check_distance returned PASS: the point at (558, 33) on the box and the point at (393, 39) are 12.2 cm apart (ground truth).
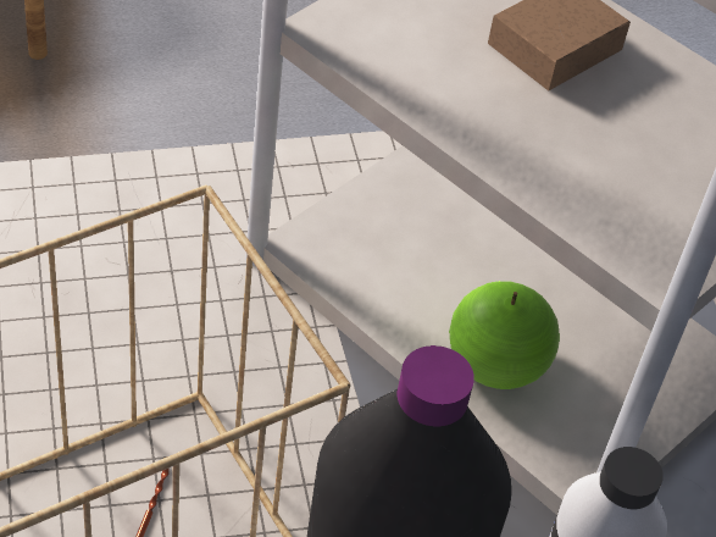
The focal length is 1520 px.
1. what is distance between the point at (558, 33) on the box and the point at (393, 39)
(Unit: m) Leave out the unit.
0.122
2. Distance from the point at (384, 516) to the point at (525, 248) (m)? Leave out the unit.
0.57
